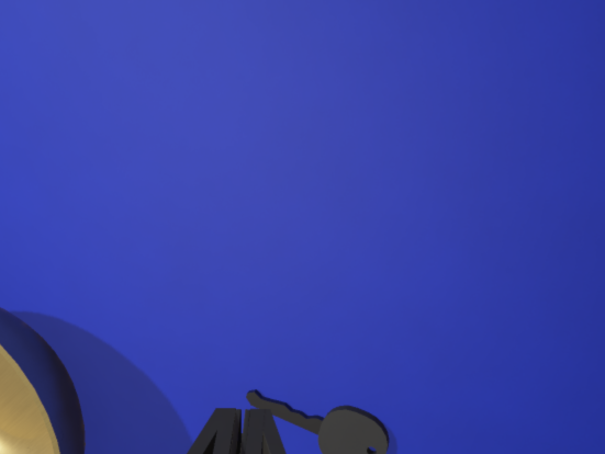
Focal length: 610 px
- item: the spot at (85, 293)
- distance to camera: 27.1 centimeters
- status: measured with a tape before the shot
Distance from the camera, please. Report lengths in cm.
27.1 centimeters.
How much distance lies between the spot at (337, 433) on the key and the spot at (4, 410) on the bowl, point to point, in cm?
Roughly 17.3 centimeters.
